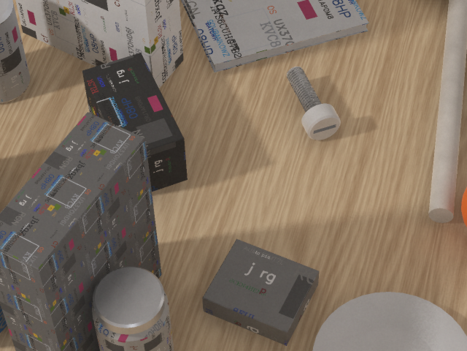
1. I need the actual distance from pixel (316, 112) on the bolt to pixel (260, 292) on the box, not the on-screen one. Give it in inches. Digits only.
8.7
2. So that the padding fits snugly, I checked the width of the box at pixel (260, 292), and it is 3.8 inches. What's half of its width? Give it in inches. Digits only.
1.9
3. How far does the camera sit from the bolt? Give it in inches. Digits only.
51.3
